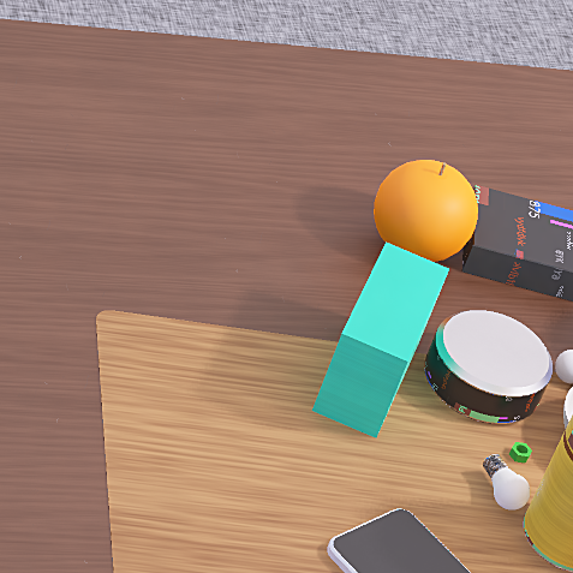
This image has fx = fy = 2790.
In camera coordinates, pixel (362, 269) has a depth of 6.6 feet.
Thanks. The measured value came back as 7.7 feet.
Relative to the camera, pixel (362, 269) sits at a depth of 7.7 feet.
